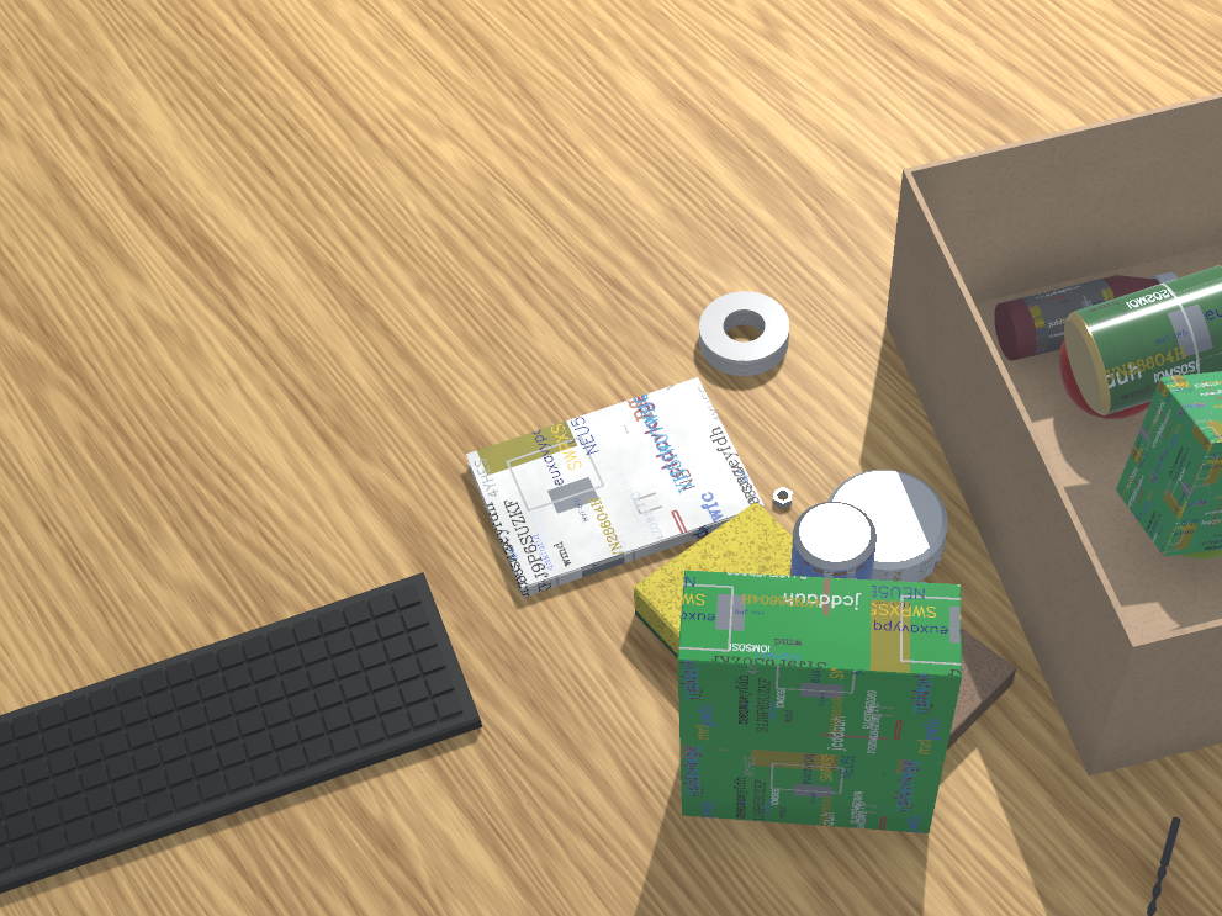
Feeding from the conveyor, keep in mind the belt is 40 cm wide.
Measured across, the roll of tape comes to 7 cm.
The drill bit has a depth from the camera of 128 cm.
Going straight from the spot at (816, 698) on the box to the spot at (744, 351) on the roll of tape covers 41 cm.
